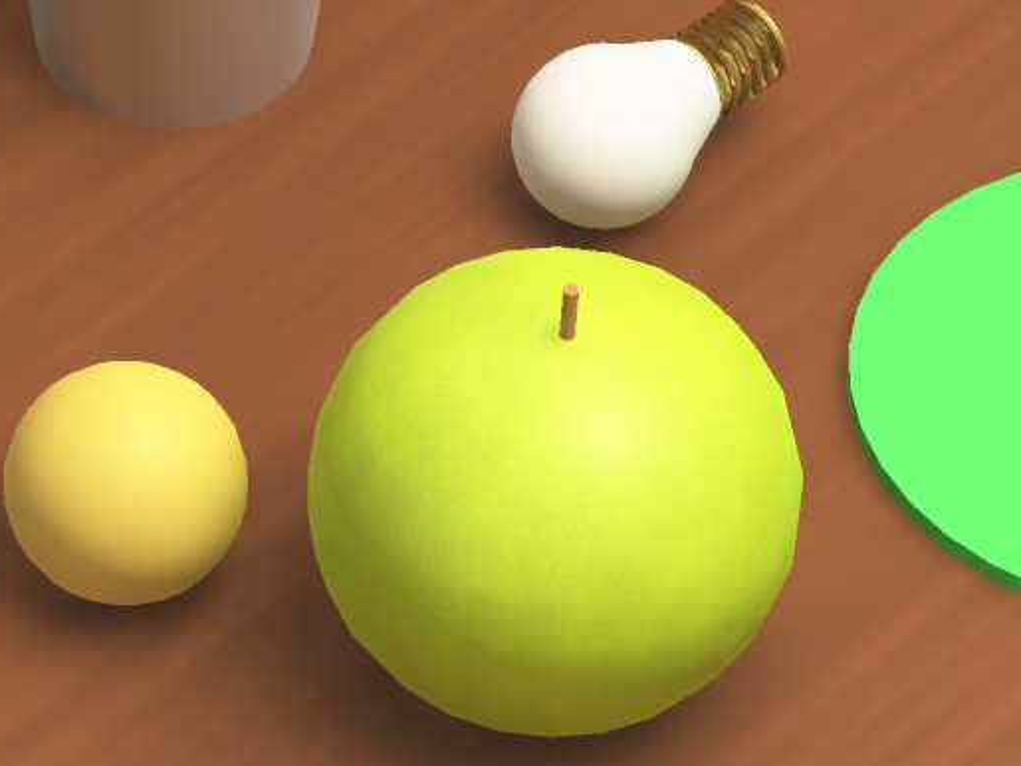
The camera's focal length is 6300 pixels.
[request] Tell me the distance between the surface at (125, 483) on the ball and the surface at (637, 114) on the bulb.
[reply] 12.5cm
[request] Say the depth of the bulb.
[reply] 106.8cm
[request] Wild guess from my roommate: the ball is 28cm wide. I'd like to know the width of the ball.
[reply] 3.9cm
